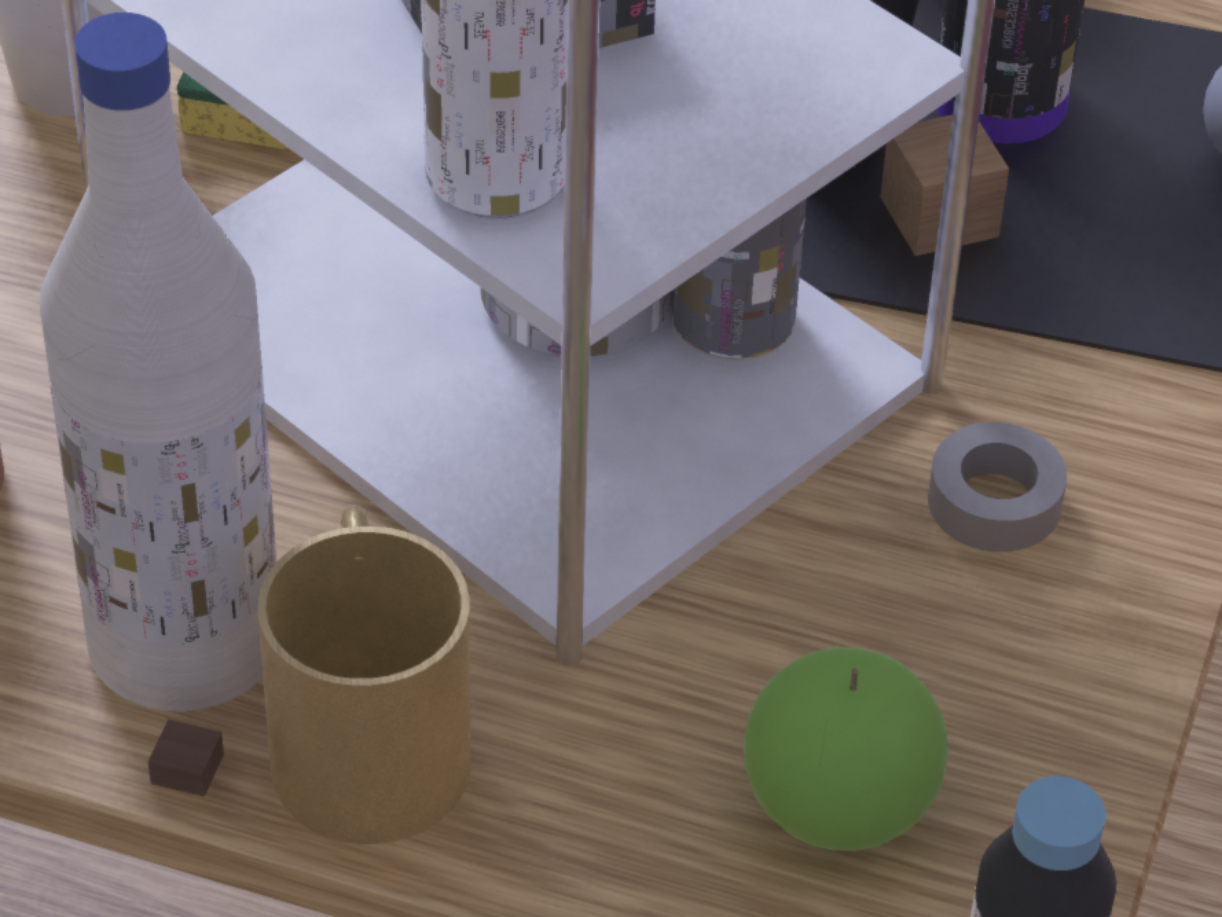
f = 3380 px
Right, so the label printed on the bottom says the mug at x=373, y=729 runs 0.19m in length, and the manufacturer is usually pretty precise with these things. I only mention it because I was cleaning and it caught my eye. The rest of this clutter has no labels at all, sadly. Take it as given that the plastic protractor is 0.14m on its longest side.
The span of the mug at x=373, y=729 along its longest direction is 0.19m.
